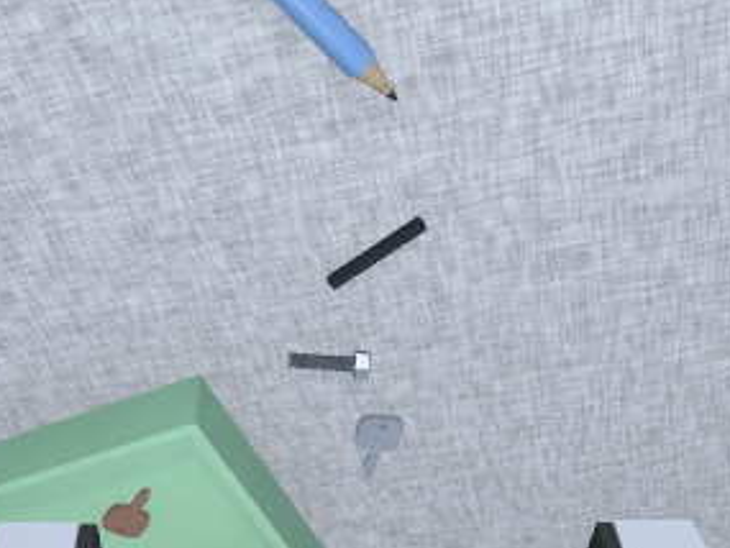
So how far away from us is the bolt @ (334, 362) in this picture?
17.2 inches

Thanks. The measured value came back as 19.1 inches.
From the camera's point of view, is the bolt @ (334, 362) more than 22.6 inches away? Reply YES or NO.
NO

